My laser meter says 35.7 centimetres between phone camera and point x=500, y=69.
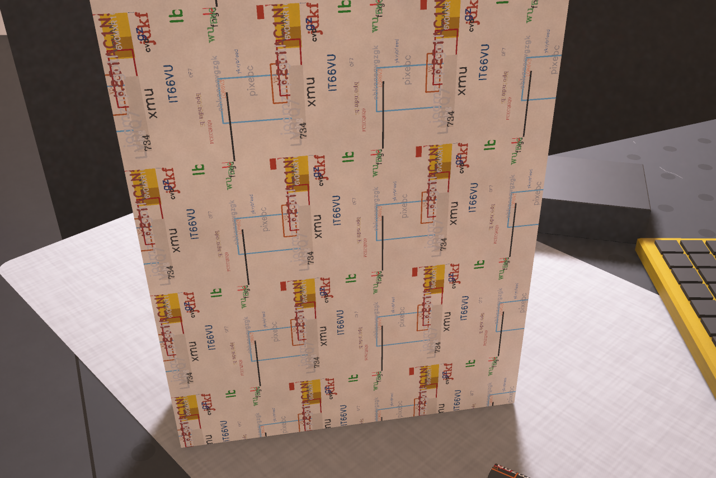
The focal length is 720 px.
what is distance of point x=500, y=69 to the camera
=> 35.7 centimetres
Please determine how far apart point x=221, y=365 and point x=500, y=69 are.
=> 22.9 centimetres
